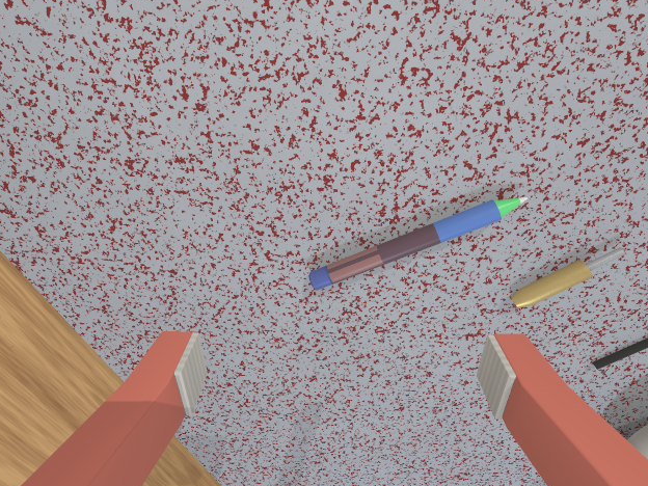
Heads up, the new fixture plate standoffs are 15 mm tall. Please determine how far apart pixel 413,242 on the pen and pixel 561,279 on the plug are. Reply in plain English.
Around 80 mm.
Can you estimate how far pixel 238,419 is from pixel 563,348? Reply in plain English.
Roughly 218 mm in a straight line.
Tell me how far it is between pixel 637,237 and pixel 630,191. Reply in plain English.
Approximately 28 mm.
